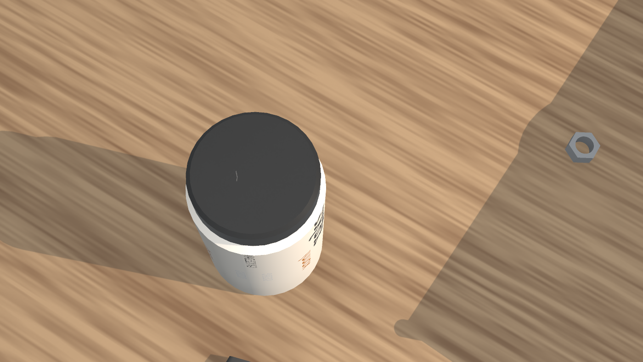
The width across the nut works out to 1.7 cm.
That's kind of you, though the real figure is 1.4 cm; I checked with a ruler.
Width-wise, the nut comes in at 1.4 cm.
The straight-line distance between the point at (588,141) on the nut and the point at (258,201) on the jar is 19.6 cm.
